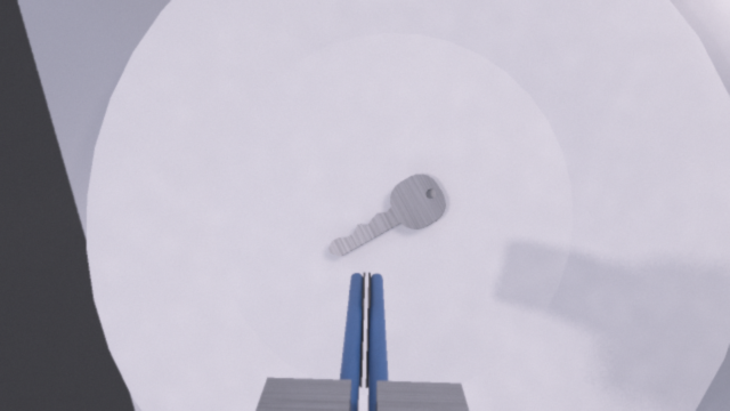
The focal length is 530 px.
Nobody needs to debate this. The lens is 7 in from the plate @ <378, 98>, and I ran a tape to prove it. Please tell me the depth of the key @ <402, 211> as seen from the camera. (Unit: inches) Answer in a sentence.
The camera is separated from the key @ <402, 211> by 7 in.
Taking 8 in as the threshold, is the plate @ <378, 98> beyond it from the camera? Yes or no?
No.
